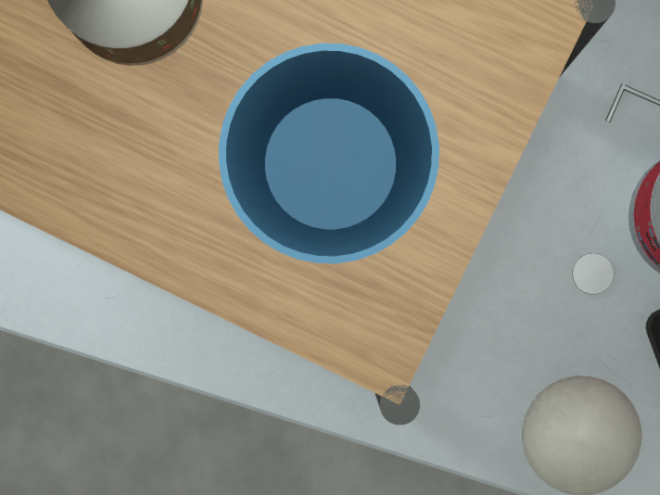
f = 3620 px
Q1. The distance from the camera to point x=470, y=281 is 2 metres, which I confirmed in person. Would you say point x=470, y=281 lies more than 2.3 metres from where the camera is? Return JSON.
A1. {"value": false}

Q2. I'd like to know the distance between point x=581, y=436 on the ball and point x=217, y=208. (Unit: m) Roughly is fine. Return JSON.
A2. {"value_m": 0.5}

